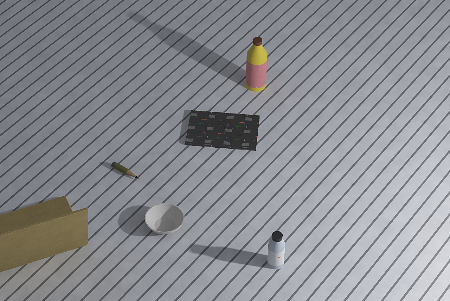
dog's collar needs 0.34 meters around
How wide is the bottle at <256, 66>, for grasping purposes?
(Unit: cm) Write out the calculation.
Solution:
Distance from the camera ≈ 390.3 cm
Edge pixels: (246, 63), (266, 64)
Span in pixels = √((266 − 246)² + (64 − 63)²) = 20 px
Focal length ≈ 1200 px
Physical span = distance from the camera × span in pixels / focal length = 390.3 × 20 / 1200 = 6.5 cm
